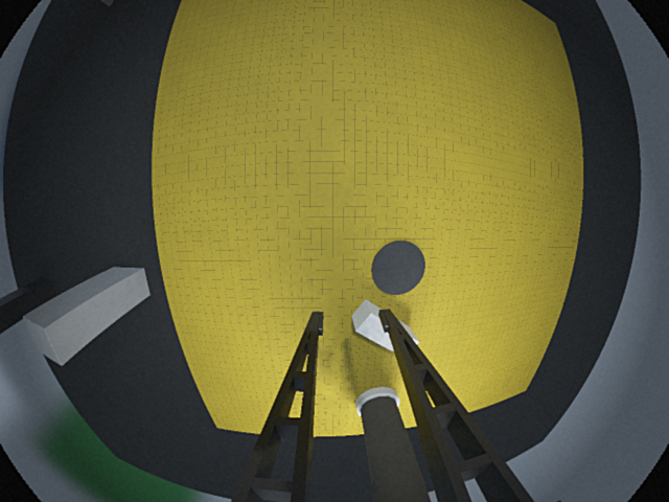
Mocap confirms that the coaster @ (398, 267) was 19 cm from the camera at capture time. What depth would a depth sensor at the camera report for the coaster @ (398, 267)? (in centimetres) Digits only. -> 19
